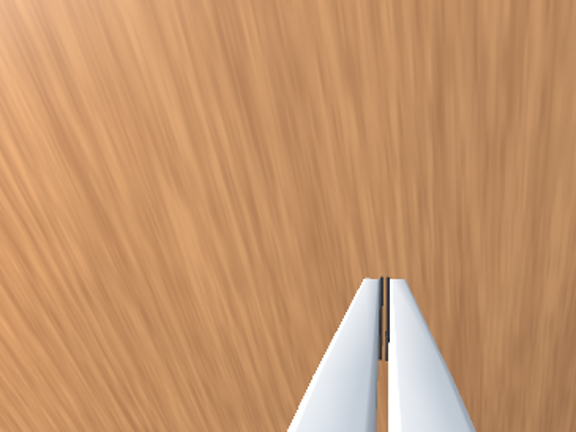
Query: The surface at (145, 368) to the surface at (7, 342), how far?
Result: ~0.09 m
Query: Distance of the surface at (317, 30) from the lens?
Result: ~0.209 m
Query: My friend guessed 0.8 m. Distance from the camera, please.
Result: ~0.209 m
